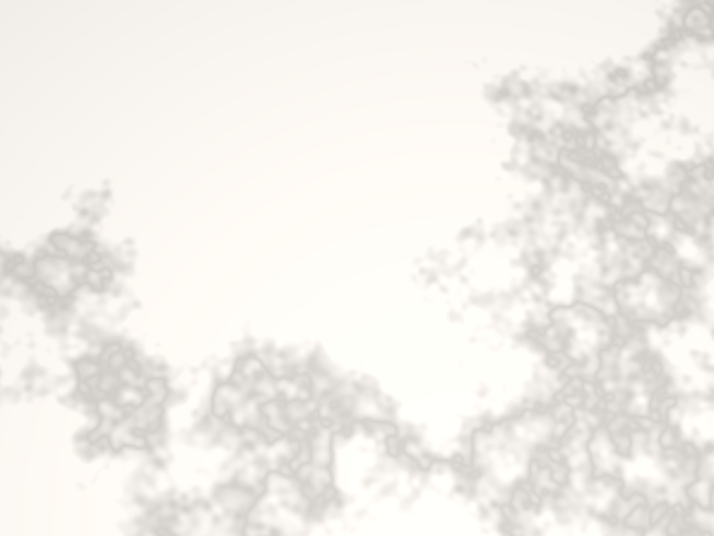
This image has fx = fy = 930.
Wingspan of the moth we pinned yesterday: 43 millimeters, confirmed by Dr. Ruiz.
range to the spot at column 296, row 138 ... 304 millimeters
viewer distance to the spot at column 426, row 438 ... 278 millimeters
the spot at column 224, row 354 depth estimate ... 278 millimeters
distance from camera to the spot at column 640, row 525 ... 278 millimeters
